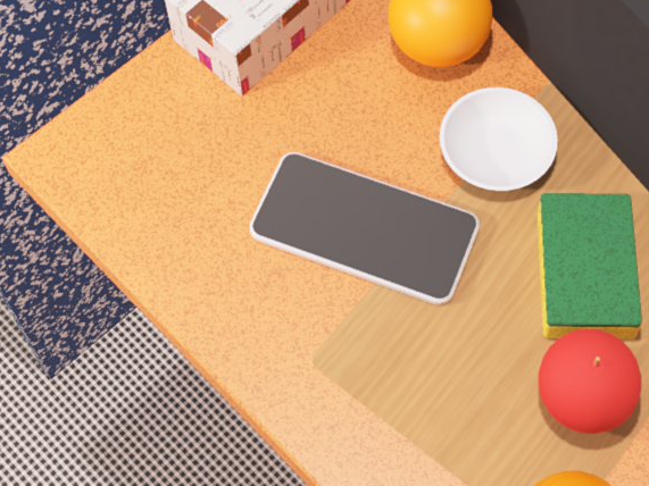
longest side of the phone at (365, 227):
156 millimeters
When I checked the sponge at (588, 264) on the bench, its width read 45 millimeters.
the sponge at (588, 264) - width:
45 millimeters
